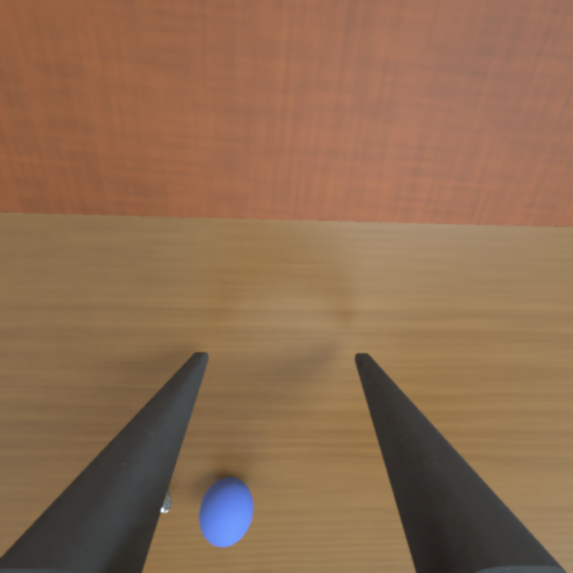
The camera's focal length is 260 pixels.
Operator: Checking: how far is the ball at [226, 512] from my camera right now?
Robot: 15.1cm, roughly.
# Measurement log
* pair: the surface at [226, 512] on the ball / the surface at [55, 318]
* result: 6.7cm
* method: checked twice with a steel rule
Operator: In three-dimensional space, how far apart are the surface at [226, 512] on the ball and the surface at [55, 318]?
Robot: 6.7cm
